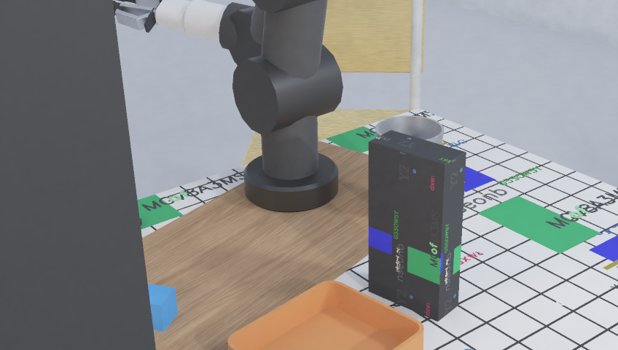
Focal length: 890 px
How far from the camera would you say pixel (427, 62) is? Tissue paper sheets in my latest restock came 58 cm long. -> Pixel (427, 62) has a depth from the camera of 416.9 cm.
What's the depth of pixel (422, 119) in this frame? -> The distance from the camera to pixel (422, 119) is 109 cm.
